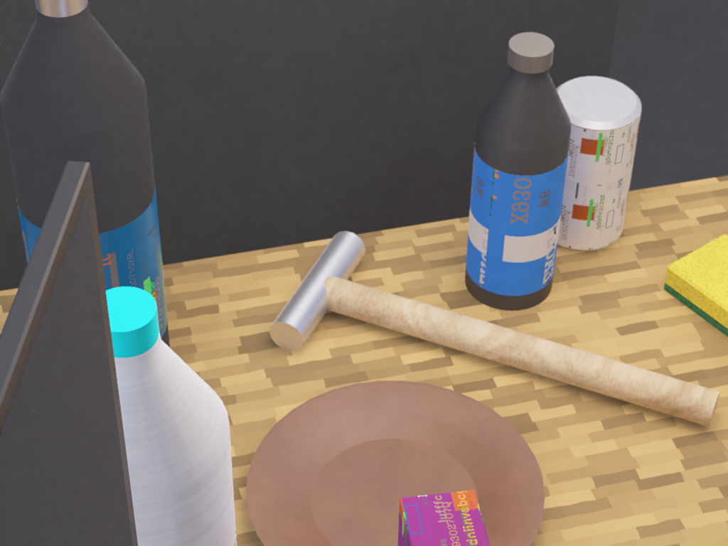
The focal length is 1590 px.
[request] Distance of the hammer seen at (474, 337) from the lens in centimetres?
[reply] Close to 111.9 centimetres.
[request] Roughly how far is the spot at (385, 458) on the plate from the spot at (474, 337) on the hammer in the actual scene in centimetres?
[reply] Approximately 11.9 centimetres.
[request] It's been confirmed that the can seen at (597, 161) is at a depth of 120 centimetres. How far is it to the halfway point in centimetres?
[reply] It works out to 60 centimetres.
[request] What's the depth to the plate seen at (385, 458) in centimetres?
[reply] 109 centimetres from the camera.
